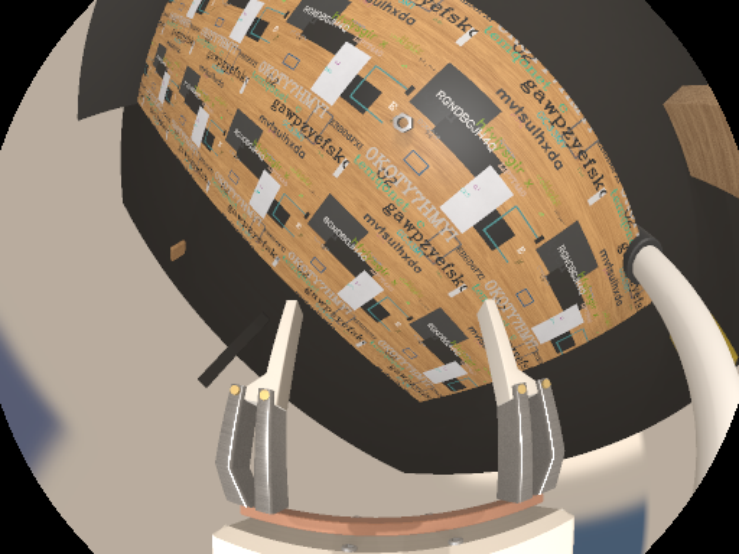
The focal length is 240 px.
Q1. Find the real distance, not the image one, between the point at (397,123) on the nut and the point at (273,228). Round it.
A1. approximately 34 cm

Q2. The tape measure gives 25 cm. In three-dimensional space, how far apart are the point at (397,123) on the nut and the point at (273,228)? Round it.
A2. 25 cm

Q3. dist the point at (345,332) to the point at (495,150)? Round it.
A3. approximately 37 cm

